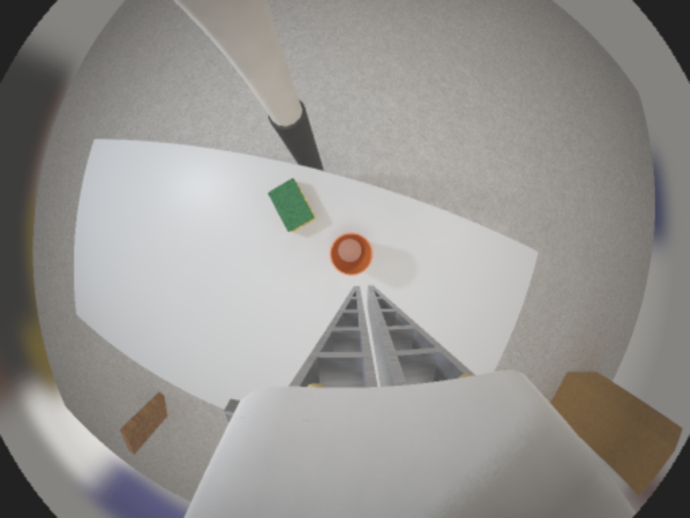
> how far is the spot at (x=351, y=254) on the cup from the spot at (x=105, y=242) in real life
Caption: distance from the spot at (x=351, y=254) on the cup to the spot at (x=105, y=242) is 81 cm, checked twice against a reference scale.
81 cm.
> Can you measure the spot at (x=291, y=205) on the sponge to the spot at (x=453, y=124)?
137.4 cm.
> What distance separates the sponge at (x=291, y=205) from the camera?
48 cm.
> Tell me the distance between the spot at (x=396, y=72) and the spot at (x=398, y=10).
76.6 cm.
